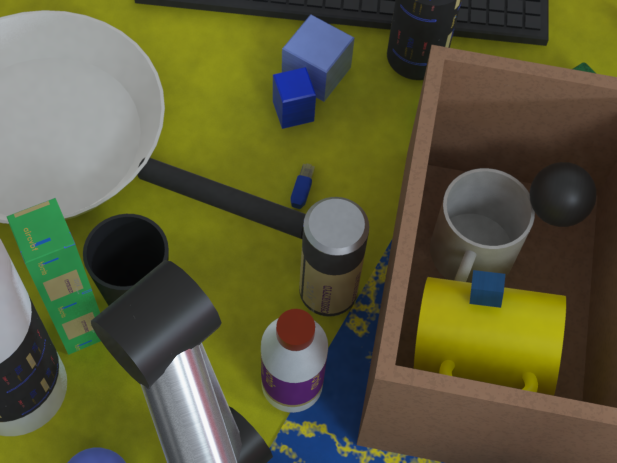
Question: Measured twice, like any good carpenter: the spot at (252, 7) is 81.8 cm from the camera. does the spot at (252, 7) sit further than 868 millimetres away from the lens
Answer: No.

